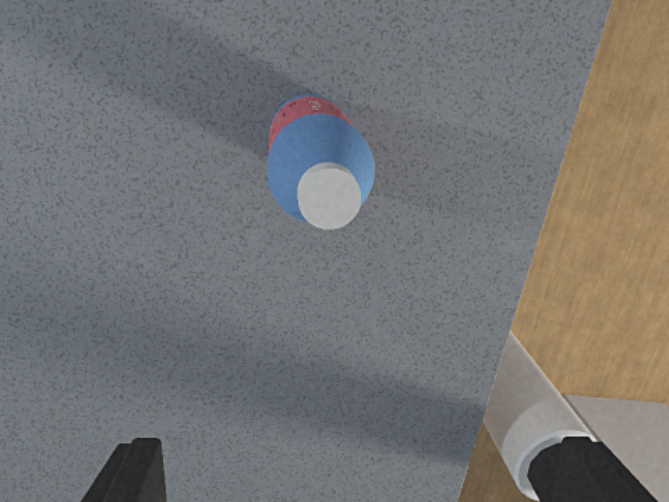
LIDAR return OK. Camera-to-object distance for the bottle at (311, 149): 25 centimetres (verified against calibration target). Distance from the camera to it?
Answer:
25 centimetres
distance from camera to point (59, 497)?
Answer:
46.7 centimetres
